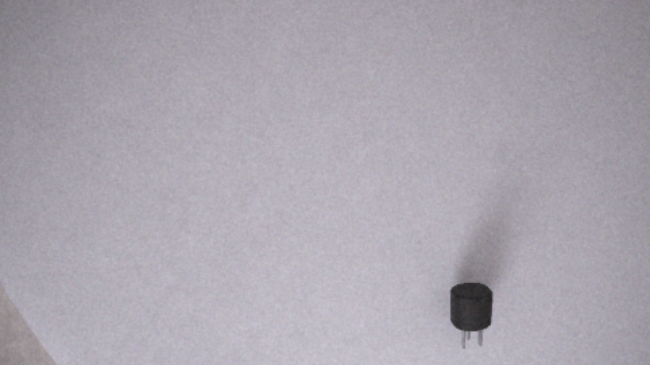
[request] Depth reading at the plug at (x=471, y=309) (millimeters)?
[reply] 222 mm
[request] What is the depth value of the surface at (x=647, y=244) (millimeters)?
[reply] 239 mm
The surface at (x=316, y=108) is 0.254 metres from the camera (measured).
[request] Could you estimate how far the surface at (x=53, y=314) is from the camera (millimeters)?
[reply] 282 mm
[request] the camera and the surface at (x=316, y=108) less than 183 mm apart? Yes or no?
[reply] no
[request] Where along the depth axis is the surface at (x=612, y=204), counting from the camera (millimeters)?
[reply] 240 mm
